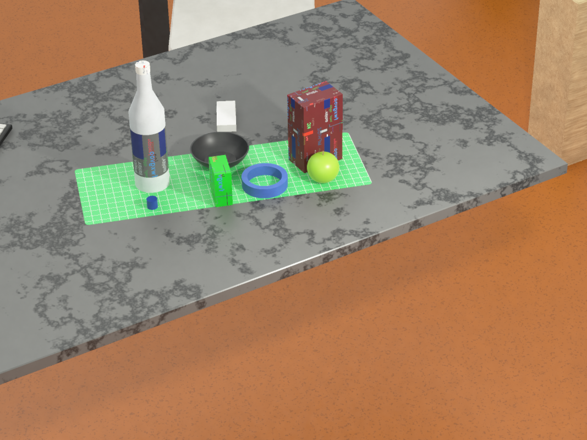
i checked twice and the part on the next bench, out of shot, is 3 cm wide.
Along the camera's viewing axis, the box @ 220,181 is 324 cm out.
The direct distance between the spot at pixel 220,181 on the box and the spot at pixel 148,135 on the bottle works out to 18 cm.
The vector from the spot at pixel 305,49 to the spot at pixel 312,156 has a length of 57 cm.
